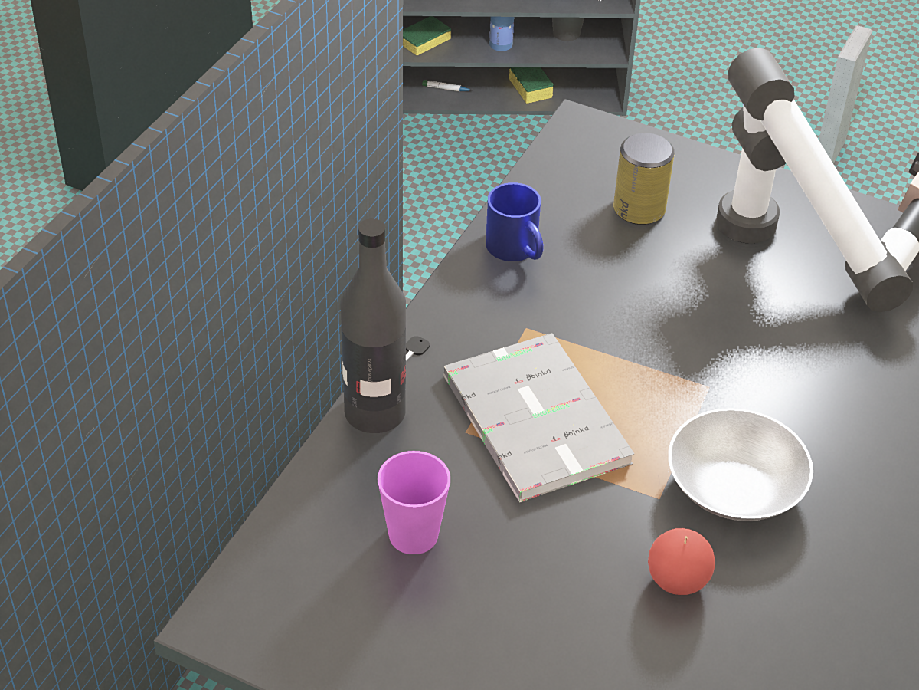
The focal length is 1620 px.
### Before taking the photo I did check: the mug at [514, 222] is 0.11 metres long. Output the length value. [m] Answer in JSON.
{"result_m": 0.11}

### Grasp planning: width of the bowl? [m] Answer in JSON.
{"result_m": 0.17}

